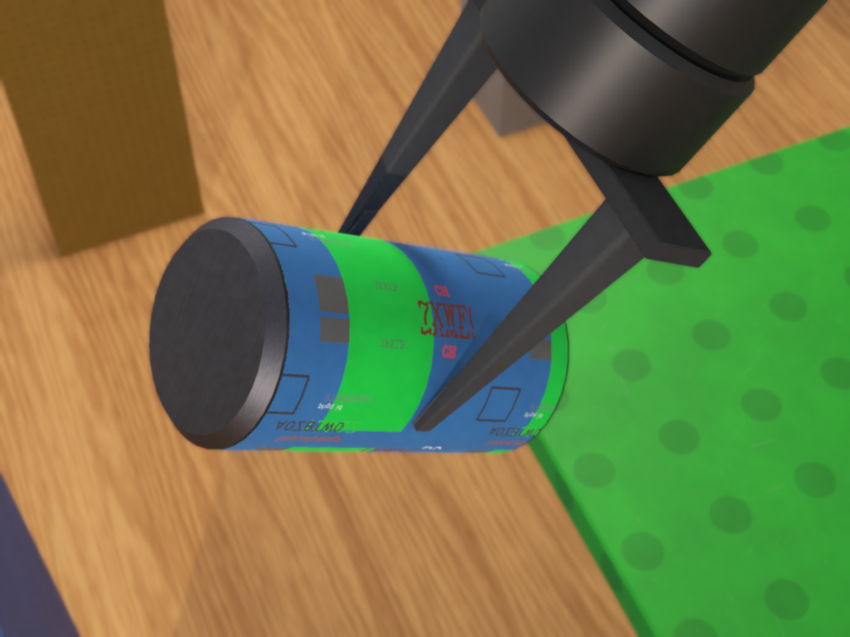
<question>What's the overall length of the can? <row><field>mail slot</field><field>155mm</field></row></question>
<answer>Approximately 132mm.</answer>
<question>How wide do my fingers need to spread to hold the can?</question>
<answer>Approximately 64mm.</answer>
